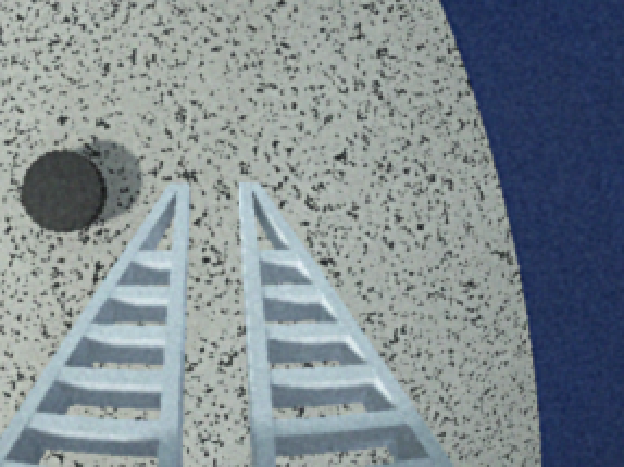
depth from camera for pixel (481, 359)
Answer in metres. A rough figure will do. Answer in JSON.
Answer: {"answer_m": 0.32}
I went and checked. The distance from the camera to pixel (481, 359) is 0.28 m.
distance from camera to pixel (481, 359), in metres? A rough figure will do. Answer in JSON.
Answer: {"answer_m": 0.28}
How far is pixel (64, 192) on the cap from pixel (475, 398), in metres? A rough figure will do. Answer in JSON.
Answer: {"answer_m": 0.25}
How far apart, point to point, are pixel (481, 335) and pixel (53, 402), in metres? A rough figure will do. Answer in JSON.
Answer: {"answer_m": 0.26}
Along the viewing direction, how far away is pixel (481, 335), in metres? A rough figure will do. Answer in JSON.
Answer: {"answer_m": 0.28}
